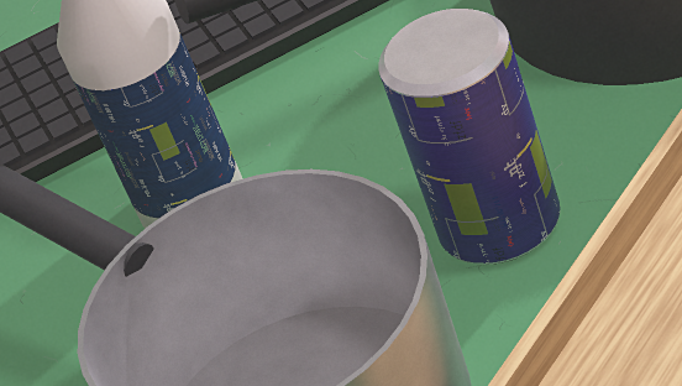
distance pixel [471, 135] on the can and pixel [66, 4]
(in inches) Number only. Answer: 9
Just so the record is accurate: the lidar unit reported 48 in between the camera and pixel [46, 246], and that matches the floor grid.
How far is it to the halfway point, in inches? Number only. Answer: 24
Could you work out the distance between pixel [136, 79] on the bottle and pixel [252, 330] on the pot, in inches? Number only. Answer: 5.8
